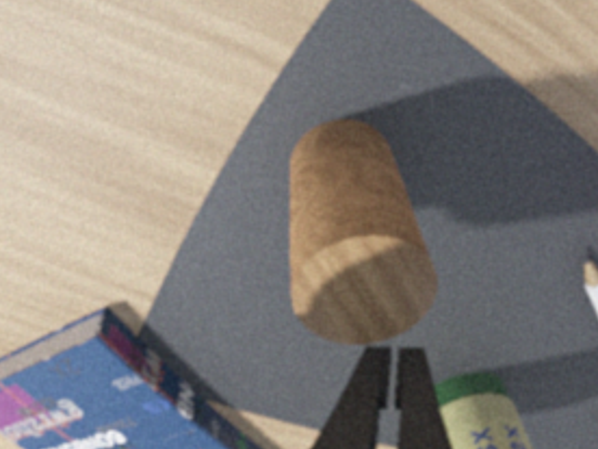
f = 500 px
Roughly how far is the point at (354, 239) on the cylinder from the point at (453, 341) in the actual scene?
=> about 5.6 inches
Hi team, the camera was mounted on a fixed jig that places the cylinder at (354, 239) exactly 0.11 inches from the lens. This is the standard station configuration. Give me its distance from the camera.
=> Roughly 4.3 inches. The 0.11 inches figure must have the wrong number or unit.
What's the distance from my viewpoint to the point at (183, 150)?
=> about 6.6 inches
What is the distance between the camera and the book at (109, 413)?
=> about 8.7 inches
